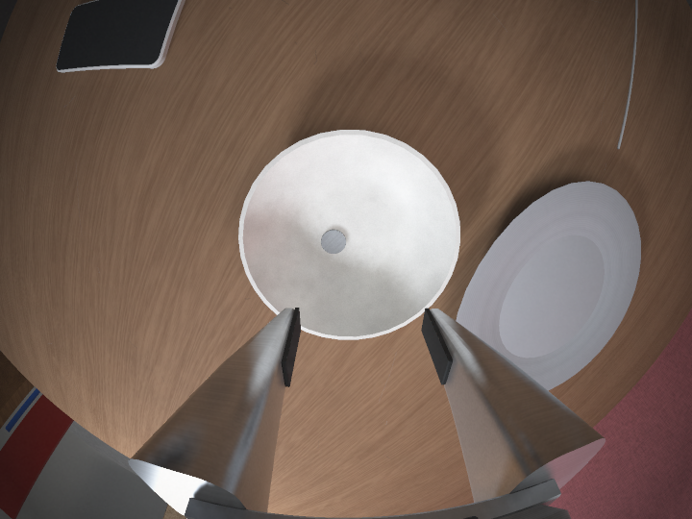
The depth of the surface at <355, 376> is 10 inches.
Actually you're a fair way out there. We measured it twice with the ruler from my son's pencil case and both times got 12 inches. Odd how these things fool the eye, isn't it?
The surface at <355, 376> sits 12 inches from the camera.
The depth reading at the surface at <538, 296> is 10 inches.
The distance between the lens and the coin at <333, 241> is 9 inches.
